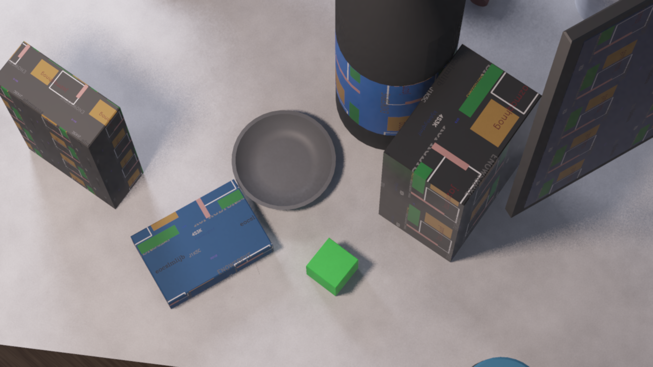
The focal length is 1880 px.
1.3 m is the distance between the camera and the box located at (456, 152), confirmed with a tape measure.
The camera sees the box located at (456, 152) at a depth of 1.3 m.
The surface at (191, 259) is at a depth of 1.43 m.
